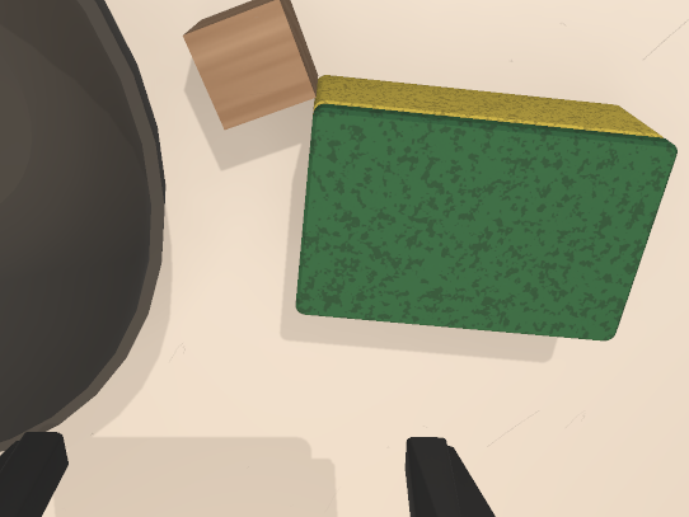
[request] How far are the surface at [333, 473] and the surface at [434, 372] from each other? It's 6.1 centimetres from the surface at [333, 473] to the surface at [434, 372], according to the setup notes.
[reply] 6.1 centimetres
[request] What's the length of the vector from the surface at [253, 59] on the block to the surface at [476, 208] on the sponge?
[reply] around 6.9 centimetres
